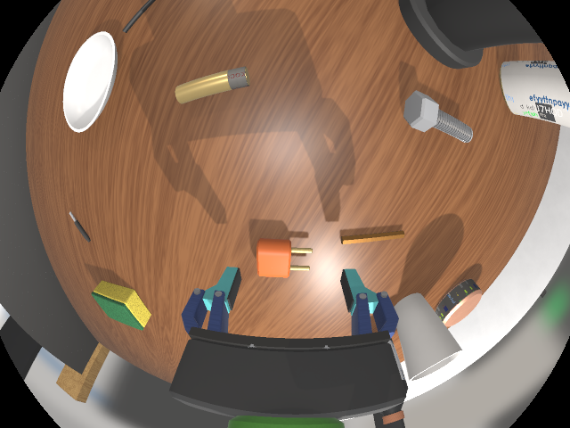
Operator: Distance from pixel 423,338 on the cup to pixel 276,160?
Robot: about 0.229 m
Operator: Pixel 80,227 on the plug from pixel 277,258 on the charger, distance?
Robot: about 0.278 m
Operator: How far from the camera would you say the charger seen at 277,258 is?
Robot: about 0.145 m
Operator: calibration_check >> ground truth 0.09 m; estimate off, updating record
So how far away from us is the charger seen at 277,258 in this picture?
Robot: 0.09 m
